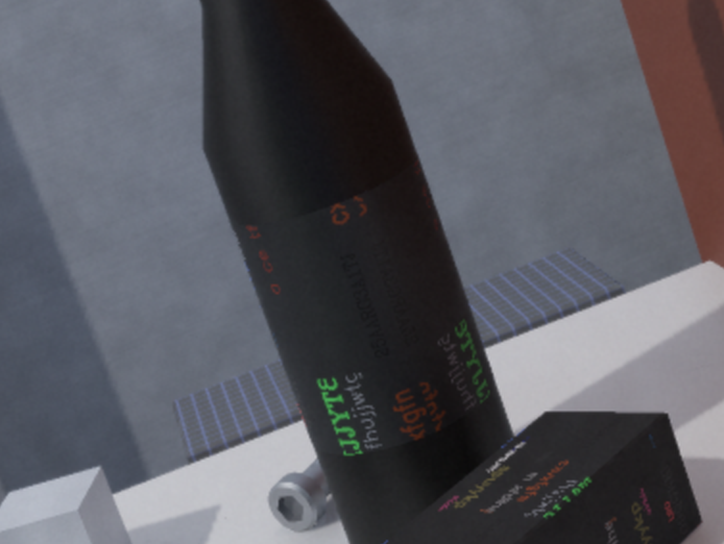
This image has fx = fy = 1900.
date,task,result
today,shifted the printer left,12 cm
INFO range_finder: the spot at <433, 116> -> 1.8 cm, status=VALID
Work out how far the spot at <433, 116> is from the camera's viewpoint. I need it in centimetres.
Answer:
About 291.8 cm, going by the photo. Is 1.8 cm a typo?
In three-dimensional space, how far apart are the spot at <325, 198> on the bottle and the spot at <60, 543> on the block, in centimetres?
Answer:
16.2 cm
